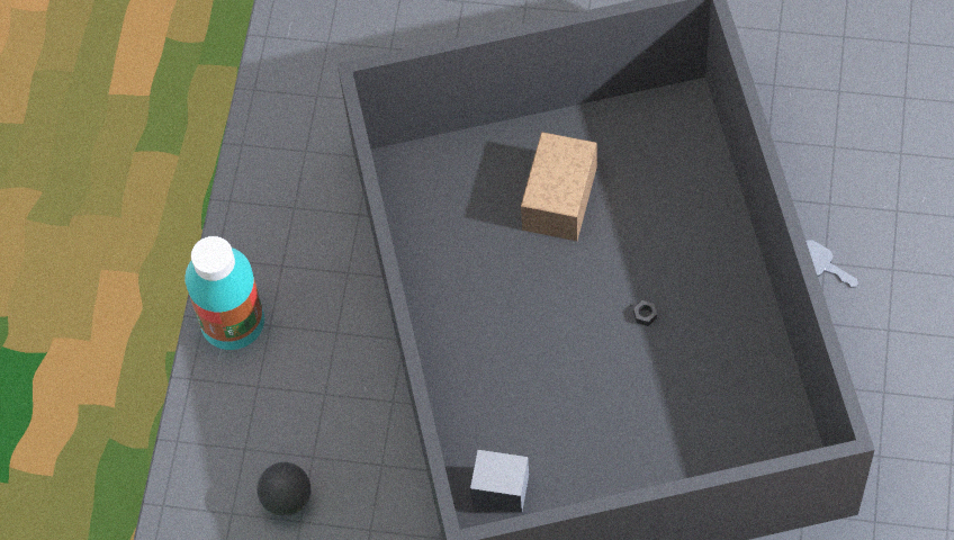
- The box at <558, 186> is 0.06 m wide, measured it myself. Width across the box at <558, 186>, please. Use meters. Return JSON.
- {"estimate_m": 0.06}
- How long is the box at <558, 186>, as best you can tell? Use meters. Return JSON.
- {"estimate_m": 0.1}
